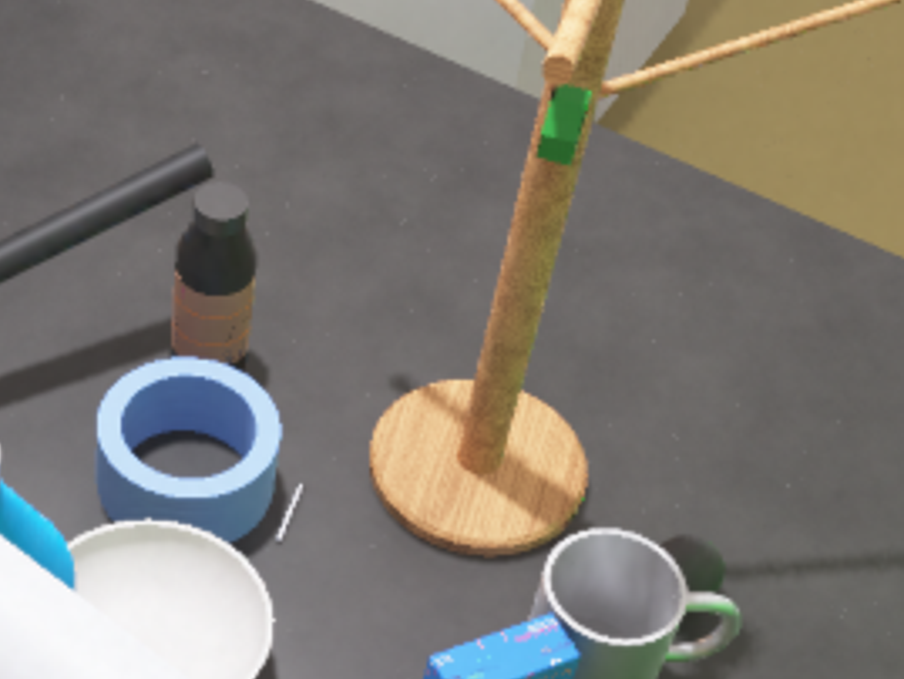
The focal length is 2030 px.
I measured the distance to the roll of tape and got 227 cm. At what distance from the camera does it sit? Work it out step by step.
Distance = 227.0 cm (your figure)
There's nothing to calculate: the depth is 227.0 cm.
